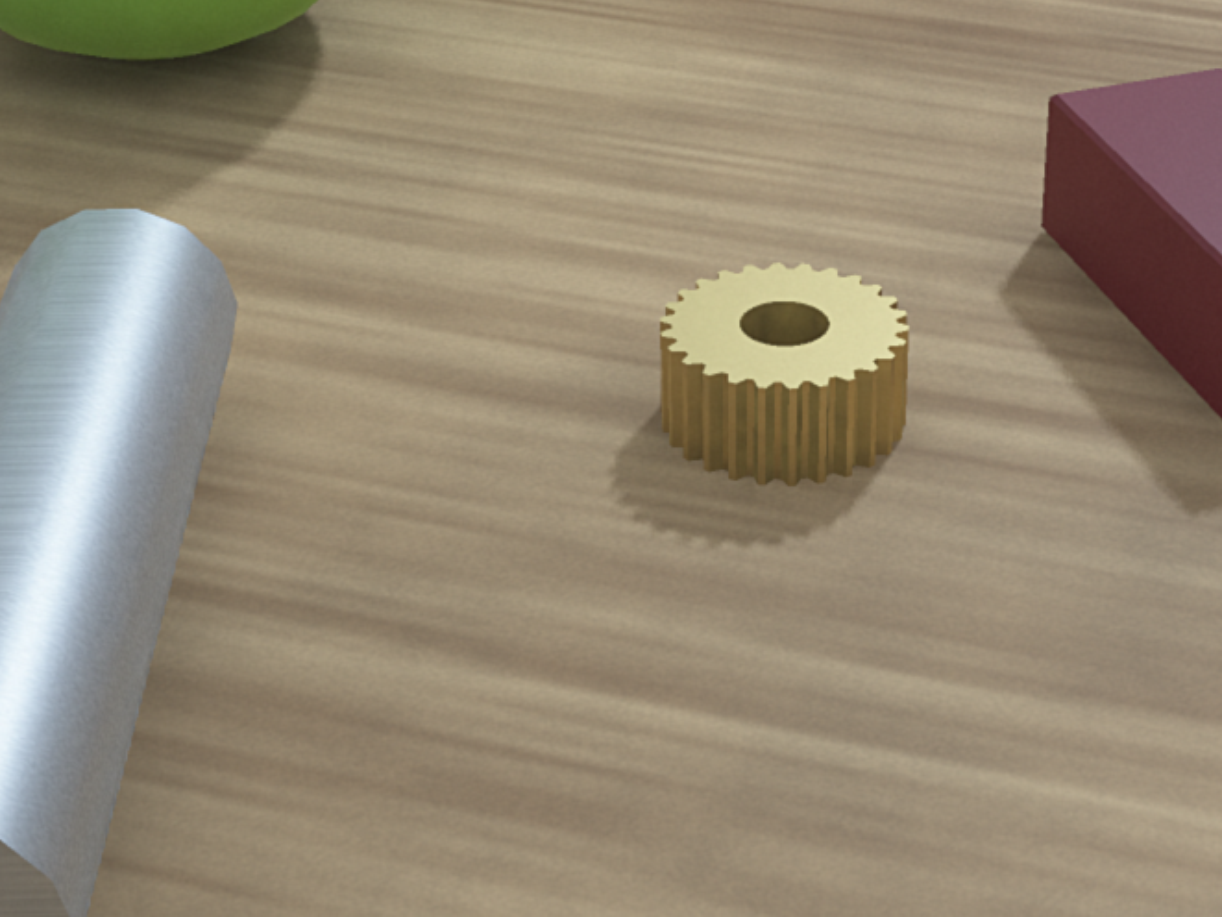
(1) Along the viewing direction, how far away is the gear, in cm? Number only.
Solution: 33.8
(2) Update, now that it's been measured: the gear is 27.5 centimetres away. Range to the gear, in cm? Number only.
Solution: 27.5
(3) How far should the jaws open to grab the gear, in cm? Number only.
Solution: 2.4
